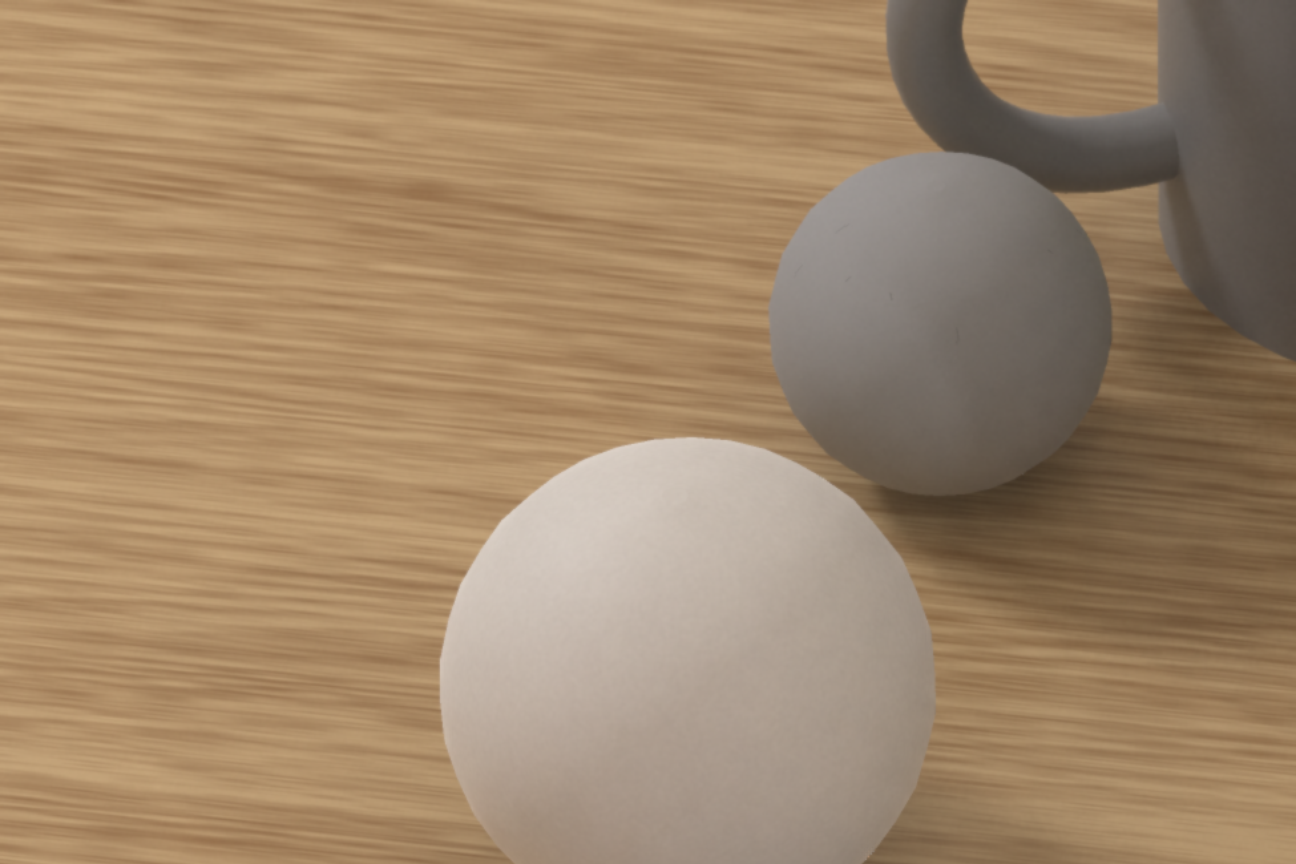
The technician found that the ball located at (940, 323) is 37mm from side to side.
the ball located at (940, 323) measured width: 37mm
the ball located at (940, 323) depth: 630mm
